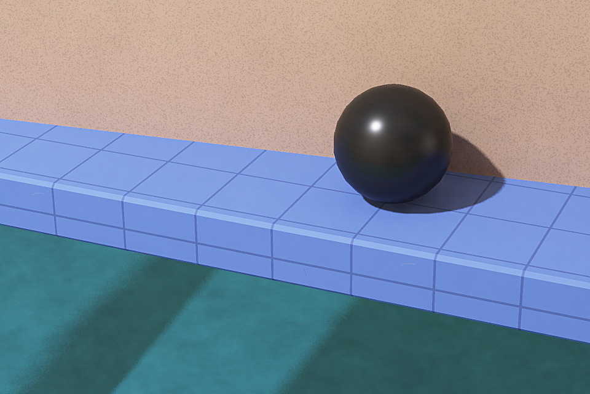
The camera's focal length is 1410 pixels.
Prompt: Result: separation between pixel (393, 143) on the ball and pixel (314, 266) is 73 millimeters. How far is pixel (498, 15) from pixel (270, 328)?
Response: 1477 millimeters

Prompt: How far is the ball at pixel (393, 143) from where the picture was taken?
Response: That's 685 millimeters.

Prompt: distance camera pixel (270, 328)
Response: Depth: 2156 millimeters.

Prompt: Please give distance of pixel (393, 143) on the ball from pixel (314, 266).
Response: It comes to 73 millimeters.

